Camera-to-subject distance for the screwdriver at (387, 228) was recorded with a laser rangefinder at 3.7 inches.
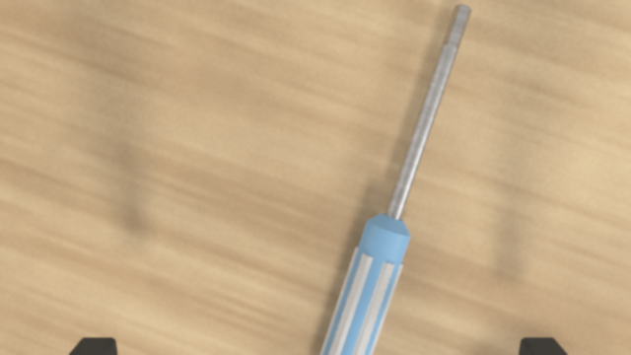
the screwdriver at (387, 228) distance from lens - 3.7 inches.
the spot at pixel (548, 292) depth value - 4 inches.
